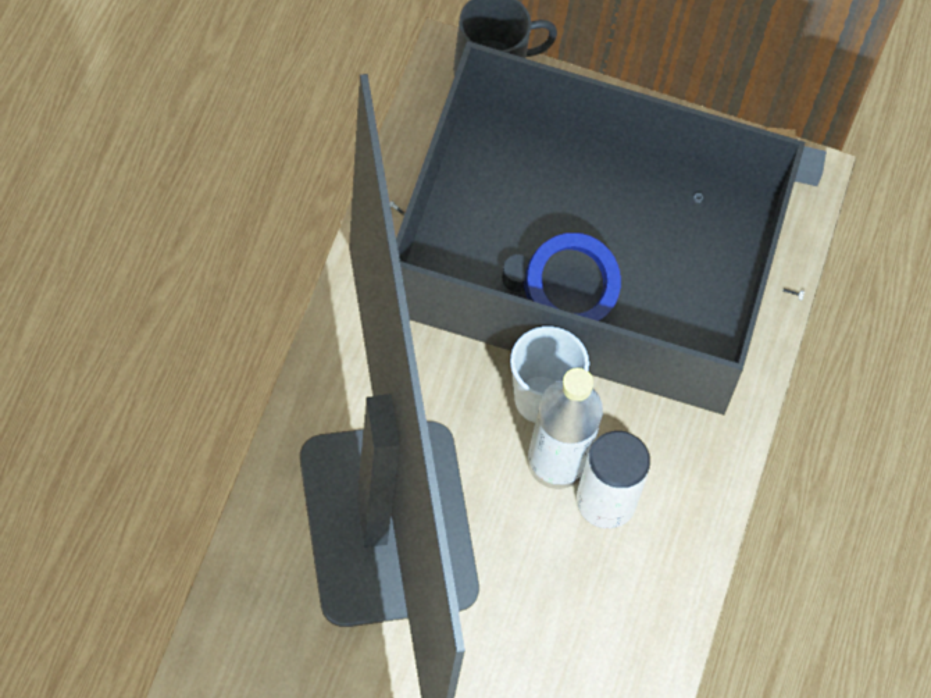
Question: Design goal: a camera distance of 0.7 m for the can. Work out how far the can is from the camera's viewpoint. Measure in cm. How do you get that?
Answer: Physical size: about 6.5 cm
Edges: (583, 469), (643, 489)
Apparent size = sqrt((643 - 583)^2 + (489 - 469)^2) = 63 px
Focal length: about 2440 px
Distance from the camera = focal length * physical size / apparent size = 2440 * 6.5 / 63 = 251.7 cm
